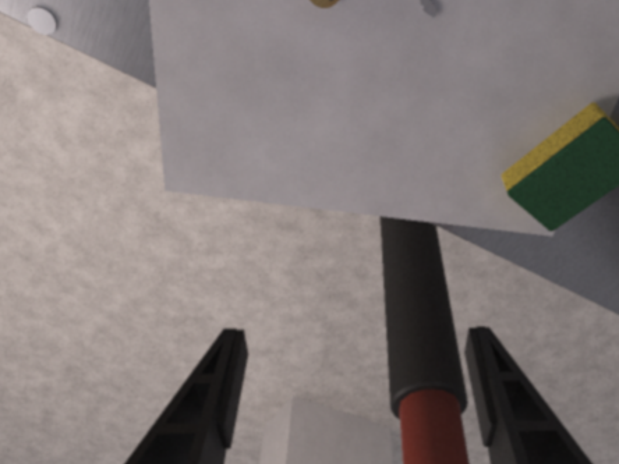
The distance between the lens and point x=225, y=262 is 71.2 inches.
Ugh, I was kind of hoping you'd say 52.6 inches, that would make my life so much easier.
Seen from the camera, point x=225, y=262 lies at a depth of 71.2 inches.
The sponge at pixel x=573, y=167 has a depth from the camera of 16 inches.
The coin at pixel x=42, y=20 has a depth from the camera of 15.6 inches.
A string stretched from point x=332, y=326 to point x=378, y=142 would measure 62.5 inches.
